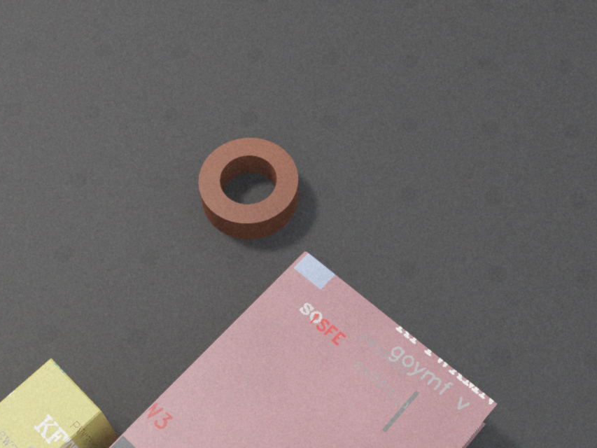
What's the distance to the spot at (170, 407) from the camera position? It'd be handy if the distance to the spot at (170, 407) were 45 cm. 44 cm
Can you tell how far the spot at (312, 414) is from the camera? 44 cm
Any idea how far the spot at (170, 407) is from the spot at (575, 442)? 20 cm
